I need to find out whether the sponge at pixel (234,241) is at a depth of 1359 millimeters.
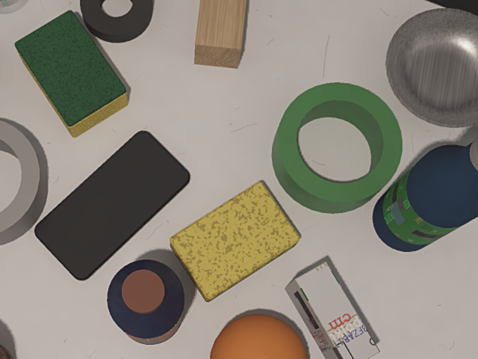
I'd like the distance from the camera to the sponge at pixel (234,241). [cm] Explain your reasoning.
Real span ≈ 6.4 cm
Endpoints: (214, 209), (254, 272)
Span in the image = √((254 − 214)² + (272 − 209)²) = 75 px
Focal length ≈ 820 px
Depth = focal length × real span / span in the image = 820 × 6.4 / 75 = 70.0 cm
